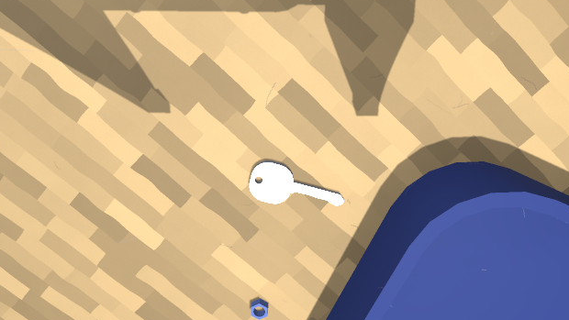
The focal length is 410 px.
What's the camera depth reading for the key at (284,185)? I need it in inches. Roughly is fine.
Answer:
8 inches
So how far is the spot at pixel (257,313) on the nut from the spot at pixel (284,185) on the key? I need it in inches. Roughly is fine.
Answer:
3 inches
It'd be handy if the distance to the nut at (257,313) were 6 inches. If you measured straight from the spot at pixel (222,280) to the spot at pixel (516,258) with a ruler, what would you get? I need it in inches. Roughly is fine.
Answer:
6 inches
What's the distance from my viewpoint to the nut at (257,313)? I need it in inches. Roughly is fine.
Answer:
9 inches
